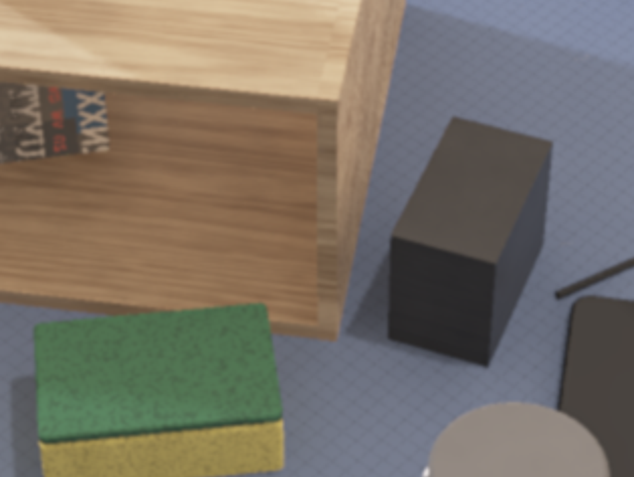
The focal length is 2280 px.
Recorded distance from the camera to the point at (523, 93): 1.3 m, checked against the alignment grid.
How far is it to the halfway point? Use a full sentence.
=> It works out to 0.65 m.
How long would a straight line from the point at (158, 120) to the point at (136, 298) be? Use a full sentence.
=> The direct distance between the point at (158, 120) and the point at (136, 298) works out to 0.137 m.
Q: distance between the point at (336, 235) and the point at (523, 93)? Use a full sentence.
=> Between the point at (336, 235) and the point at (523, 93), the distance is 0.233 m.
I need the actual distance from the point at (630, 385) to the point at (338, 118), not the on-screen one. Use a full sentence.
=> A straight line from the point at (630, 385) to the point at (338, 118) would be 0.208 m long.
